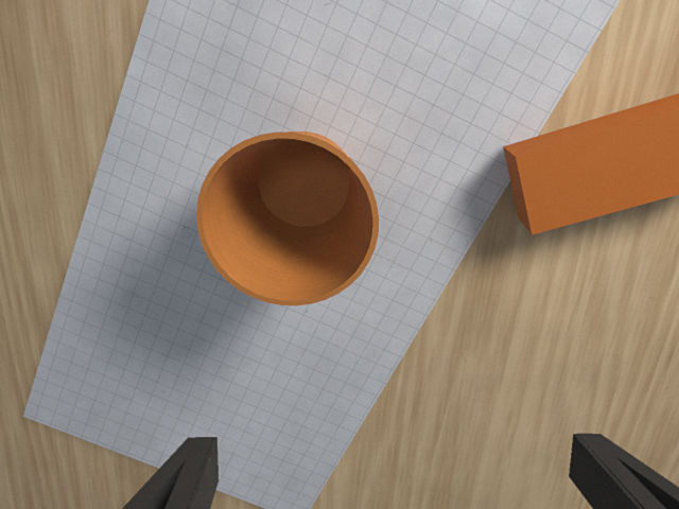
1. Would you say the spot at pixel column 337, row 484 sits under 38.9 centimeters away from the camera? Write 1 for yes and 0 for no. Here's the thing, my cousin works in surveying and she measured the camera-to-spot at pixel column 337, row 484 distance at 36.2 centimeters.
1
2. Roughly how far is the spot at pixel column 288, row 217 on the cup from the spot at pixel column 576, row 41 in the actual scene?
I get 16.2 centimeters.
